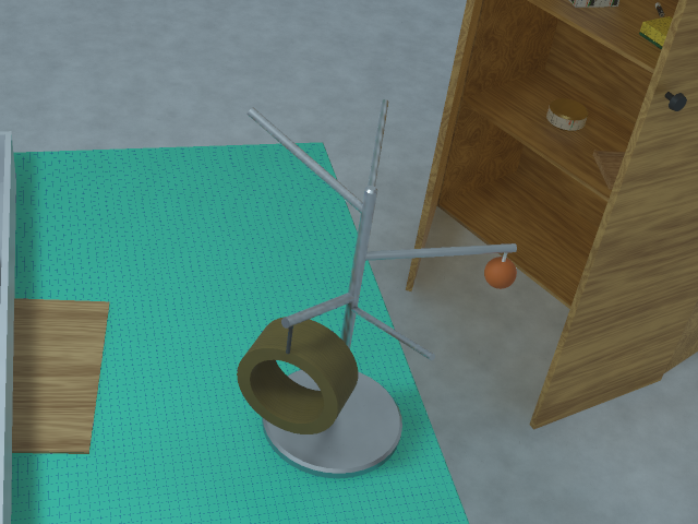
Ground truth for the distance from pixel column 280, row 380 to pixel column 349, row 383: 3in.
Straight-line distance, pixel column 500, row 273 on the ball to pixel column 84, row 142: 62in.
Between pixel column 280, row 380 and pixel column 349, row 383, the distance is 3in.
